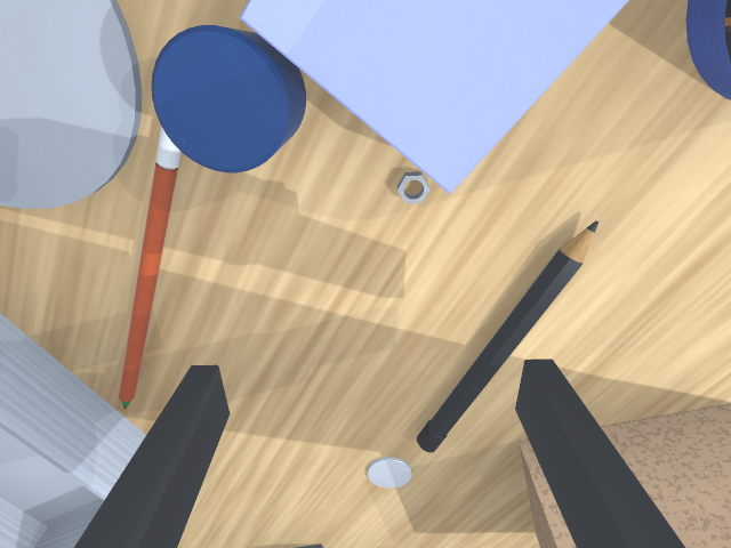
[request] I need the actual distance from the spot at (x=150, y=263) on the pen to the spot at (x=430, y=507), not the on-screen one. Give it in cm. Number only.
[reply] 19.8
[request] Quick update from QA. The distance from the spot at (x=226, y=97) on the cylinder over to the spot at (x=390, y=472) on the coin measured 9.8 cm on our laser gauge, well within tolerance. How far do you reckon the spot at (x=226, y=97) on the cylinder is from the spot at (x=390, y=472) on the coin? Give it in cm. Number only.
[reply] 9.8
